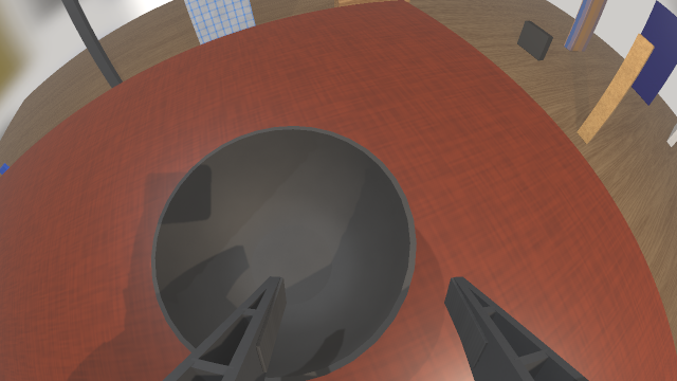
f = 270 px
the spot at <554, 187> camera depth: 19.3 cm
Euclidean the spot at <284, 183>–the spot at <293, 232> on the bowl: 3.4 cm
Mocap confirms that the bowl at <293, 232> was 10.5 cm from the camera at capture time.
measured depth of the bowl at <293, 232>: 10.5 cm
